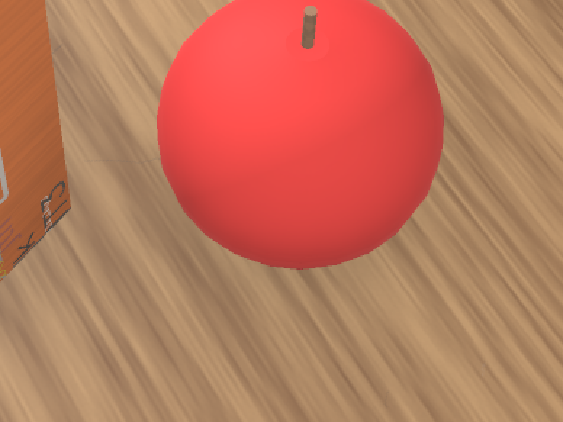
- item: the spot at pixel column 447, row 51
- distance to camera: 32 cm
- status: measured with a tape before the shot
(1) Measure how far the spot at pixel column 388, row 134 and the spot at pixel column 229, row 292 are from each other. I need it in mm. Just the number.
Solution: 49
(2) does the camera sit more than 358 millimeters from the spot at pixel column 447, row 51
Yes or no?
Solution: No.
